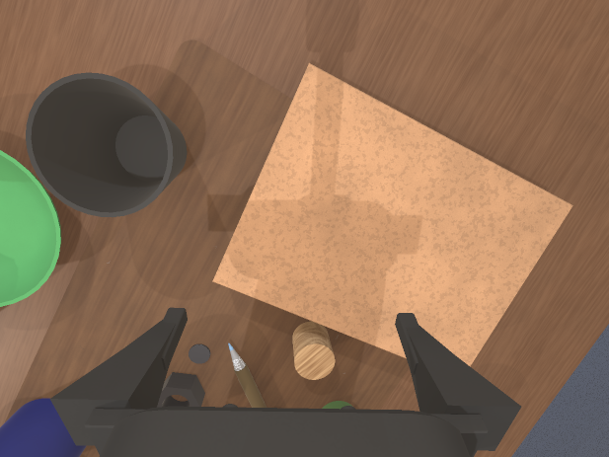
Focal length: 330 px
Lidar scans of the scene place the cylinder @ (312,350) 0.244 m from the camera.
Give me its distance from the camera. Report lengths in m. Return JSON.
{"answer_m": 0.244}
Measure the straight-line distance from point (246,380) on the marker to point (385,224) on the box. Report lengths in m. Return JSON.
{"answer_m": 0.172}
